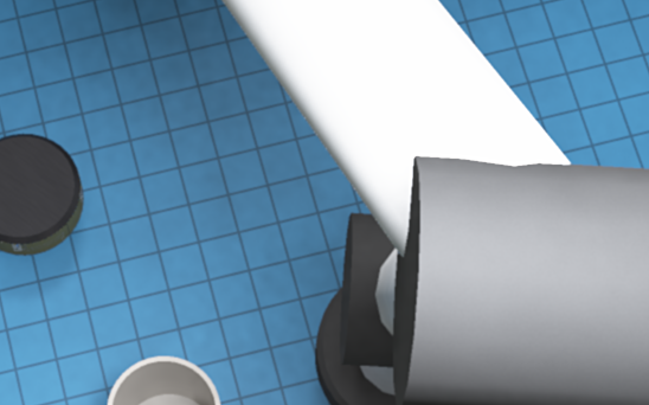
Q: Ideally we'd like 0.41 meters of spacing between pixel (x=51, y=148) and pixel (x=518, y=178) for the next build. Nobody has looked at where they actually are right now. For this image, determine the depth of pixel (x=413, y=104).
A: 0.624 meters.
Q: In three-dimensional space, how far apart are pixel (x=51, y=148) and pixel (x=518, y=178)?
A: Looks like 0.638 meters.
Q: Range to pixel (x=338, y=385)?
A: 1.123 meters from the camera.
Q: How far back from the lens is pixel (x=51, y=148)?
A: Depth: 1.169 meters.
